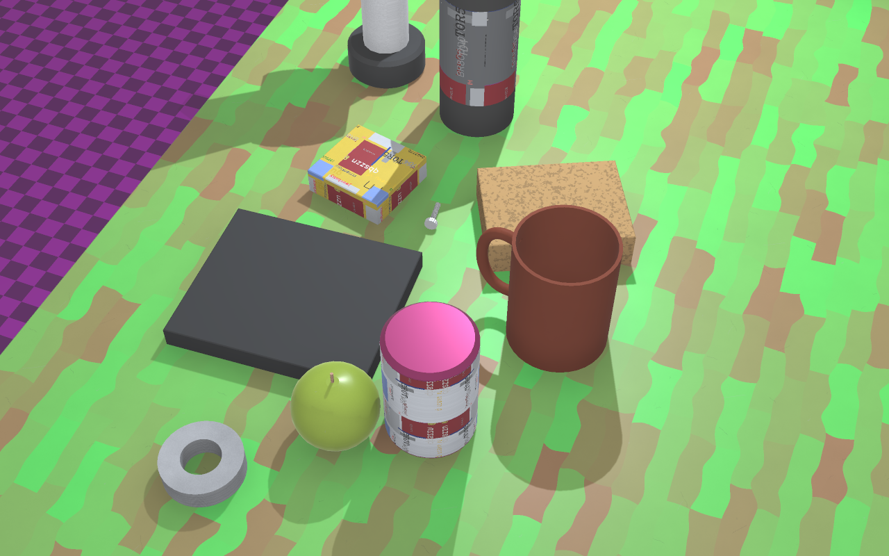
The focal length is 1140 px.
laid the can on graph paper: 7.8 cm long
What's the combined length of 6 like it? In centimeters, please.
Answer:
46.8 cm
